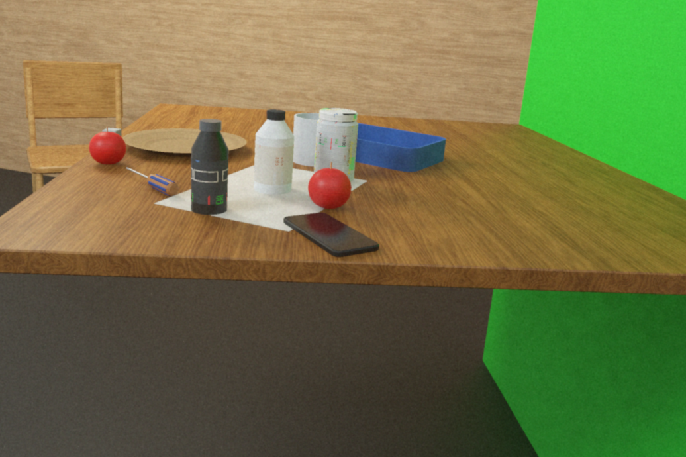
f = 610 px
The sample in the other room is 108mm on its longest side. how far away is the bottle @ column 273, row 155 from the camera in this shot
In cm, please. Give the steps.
Real span ~ 13.4 cm
Edge pixels: (272, 194), (276, 109)
Span in the image = sqrt((276 - 272)**2 + (194 - 109)**2) = 85 px
Distance = focal length * real span / span in the image = 610 * 13.4 / 85 = 96.2 cm
